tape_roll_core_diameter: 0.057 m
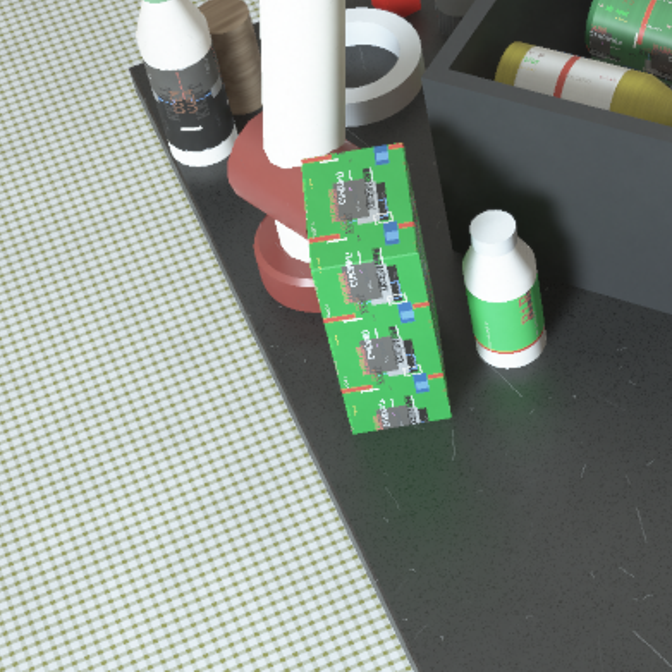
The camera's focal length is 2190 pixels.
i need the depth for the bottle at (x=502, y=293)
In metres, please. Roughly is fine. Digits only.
1.4
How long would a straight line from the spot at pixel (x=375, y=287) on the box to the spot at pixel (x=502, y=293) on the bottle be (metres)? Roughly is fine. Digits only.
0.1
